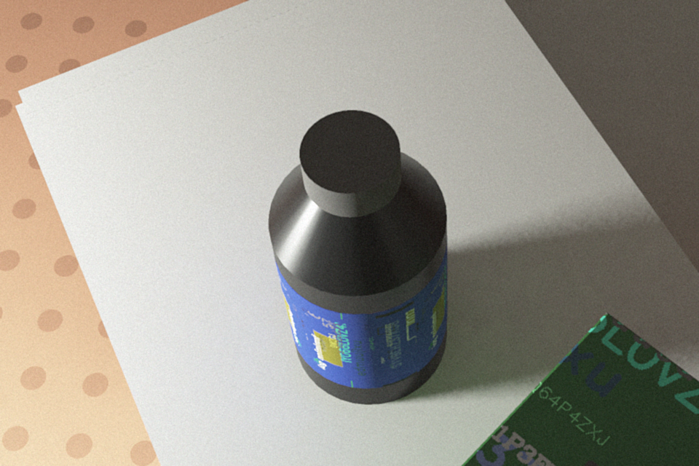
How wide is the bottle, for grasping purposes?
55 millimeters wide.
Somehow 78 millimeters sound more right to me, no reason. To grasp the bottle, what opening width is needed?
I'd say 55 millimeters.
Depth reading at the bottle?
It's about 382 millimeters away.
